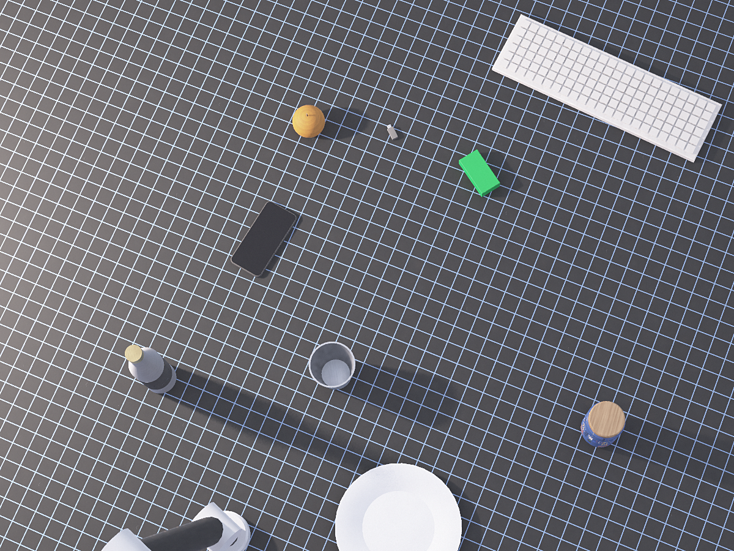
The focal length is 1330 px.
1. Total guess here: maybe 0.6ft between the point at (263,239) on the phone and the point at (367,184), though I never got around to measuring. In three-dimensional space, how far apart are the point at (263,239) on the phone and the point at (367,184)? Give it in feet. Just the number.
0.7
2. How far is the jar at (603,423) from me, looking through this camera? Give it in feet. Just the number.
7.7
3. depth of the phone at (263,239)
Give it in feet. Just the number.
8.5
